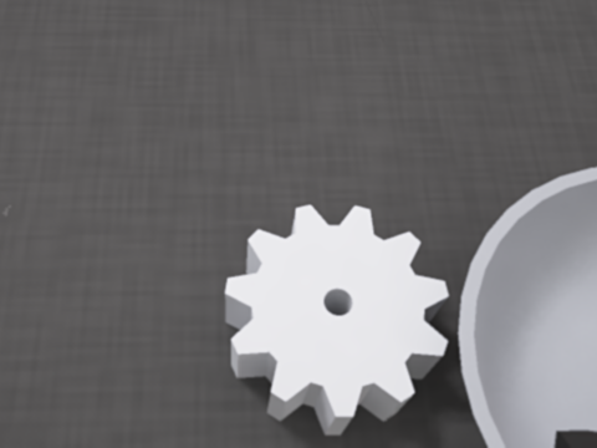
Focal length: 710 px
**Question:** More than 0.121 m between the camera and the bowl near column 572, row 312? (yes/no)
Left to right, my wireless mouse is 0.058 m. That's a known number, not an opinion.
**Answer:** yes

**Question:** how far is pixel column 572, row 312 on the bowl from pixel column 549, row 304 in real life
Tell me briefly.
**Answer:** Approximately 0.006 m.

